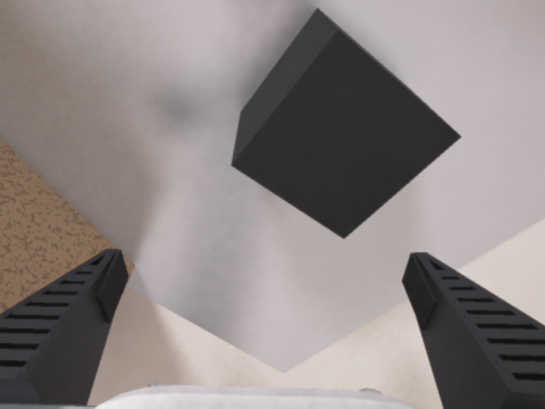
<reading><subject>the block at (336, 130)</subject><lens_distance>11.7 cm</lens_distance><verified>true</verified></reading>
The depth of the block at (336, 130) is 11.7 cm.
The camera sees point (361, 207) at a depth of 13.3 cm.
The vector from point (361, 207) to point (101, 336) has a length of 9.7 cm.
